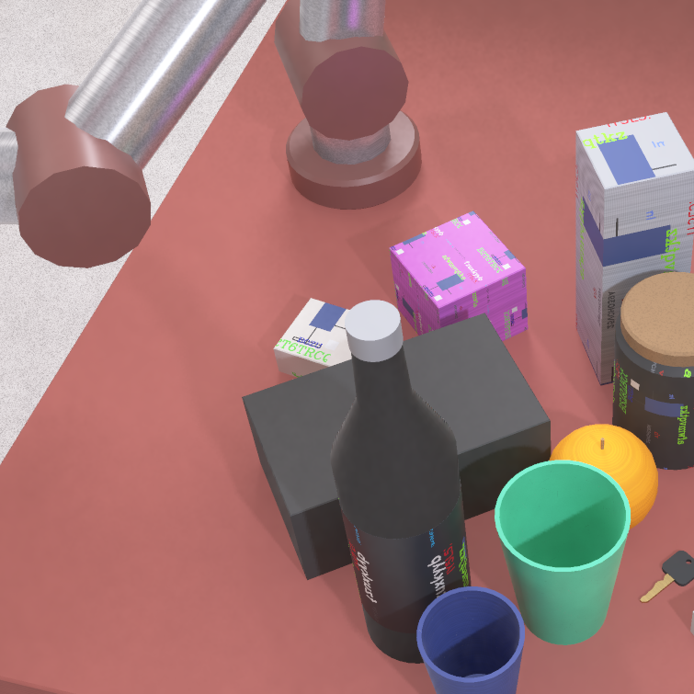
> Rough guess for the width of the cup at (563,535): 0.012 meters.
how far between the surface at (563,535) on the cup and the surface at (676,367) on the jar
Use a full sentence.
The surface at (563,535) on the cup and the surface at (676,367) on the jar are 0.14 meters apart.
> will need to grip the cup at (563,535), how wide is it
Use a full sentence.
The physical width of the cup at (563,535) comes out to 0.081 meters.
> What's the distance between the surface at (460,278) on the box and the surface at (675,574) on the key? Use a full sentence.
Going straight from the surface at (460,278) on the box to the surface at (675,574) on the key covers 0.284 meters.
